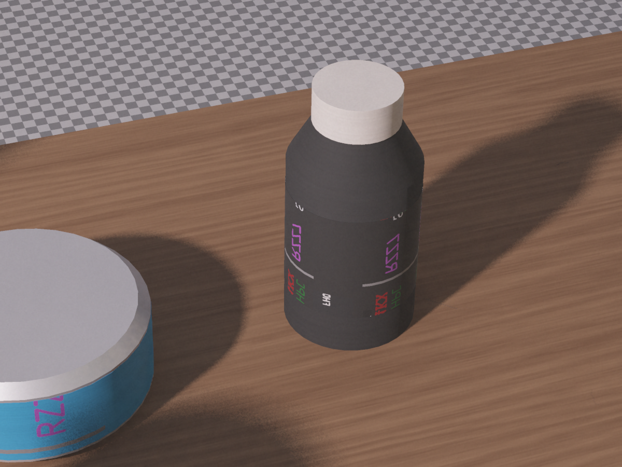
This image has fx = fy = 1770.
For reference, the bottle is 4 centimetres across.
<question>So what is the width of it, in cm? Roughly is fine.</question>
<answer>4</answer>
